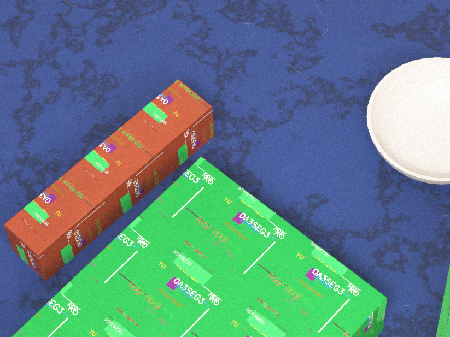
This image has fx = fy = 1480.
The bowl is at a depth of 122 cm.
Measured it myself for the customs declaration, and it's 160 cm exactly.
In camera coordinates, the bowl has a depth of 160 cm.
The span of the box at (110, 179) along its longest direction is 25 cm.
